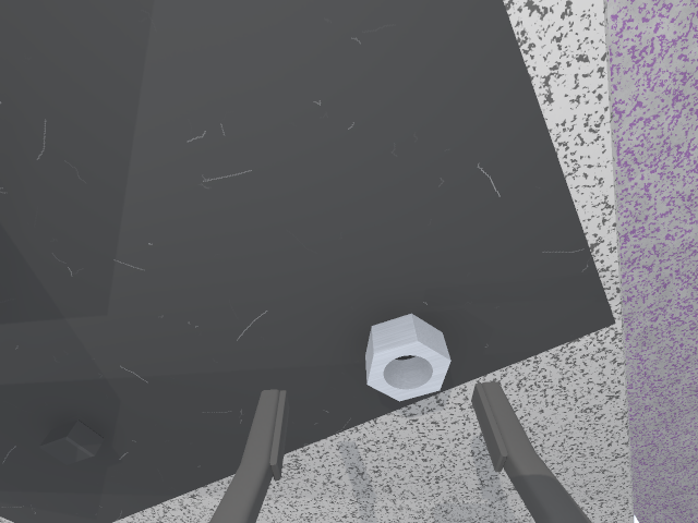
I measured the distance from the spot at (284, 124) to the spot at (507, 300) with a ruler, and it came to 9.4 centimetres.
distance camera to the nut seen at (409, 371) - 14.4 centimetres
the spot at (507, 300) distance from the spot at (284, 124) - 9.4 centimetres
